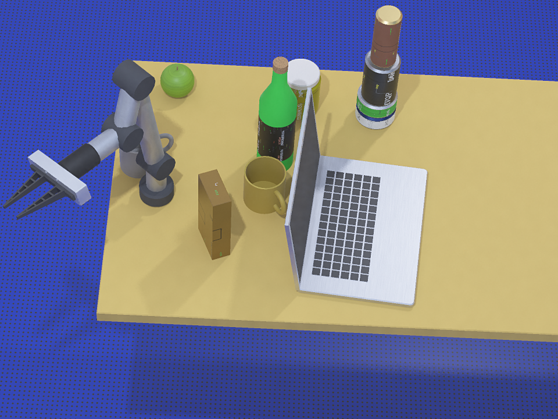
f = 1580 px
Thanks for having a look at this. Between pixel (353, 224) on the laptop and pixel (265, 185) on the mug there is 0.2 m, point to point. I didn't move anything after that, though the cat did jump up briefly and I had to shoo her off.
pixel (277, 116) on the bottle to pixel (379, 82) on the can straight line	0.24 m
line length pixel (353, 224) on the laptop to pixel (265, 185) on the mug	0.2 m
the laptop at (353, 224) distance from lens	3.12 m
